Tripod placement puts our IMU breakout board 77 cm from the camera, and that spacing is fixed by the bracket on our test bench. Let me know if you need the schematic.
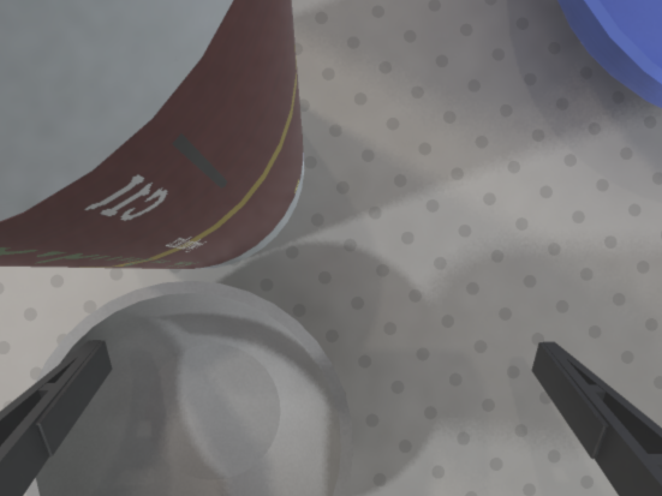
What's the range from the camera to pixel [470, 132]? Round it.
Along the camera's viewing axis, pixel [470, 132] is 14 cm out.
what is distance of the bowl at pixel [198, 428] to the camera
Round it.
The bowl at pixel [198, 428] has a depth from the camera of 13 cm.
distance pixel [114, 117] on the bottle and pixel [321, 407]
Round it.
Measured in 3D, the distance from pixel [114, 117] on the bottle to pixel [321, 407] is 10 cm.
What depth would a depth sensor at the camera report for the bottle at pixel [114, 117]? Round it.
Measured from the camera, the bottle at pixel [114, 117] is 3 cm away.
